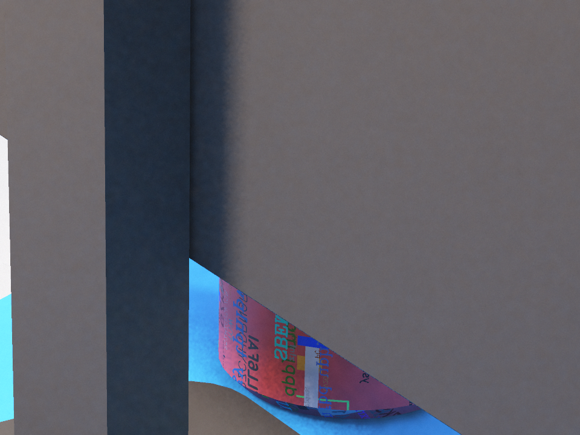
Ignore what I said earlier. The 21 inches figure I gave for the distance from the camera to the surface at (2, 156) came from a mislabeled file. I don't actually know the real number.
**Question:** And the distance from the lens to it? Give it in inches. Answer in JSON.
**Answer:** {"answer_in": 111.8}

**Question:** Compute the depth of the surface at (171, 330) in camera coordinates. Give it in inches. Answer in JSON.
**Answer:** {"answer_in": 26.6}

